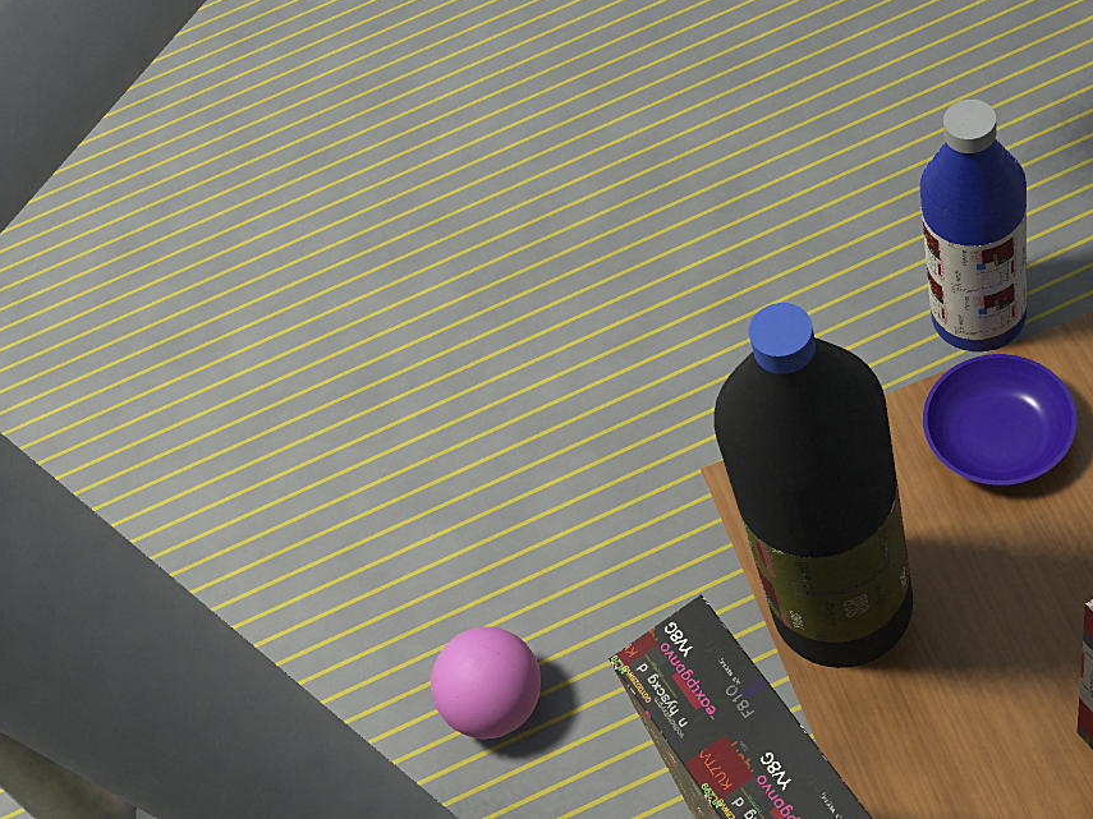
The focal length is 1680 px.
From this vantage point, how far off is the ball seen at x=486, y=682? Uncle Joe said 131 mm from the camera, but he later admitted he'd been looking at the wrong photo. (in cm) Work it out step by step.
Physical size ~ 6.5 cm
Edge pixels: (431, 682), (540, 682)
Size in pixels = 540 - 431 = 109 px
Depth = focal length * physical size / size in pixels = 1680 * 6.5 / 109 = 100.2 cm
